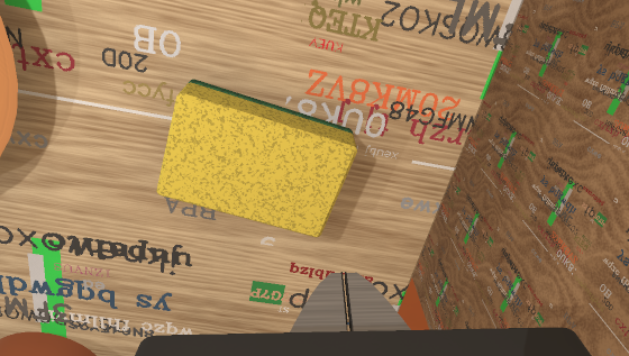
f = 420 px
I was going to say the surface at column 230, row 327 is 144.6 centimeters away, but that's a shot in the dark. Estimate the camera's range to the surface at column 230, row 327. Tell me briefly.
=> It's 33.9 centimeters away.
